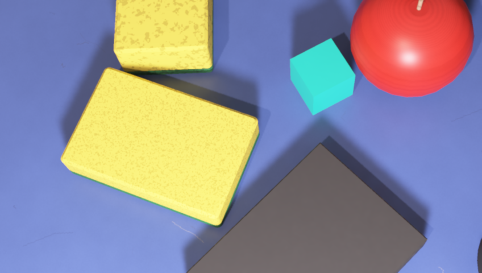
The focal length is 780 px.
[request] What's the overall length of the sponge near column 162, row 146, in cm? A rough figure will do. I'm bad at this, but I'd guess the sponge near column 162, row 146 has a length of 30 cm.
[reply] I'd put the sponge near column 162, row 146 at 11 cm.
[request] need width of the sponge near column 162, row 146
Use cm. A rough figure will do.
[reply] 7 cm or so.
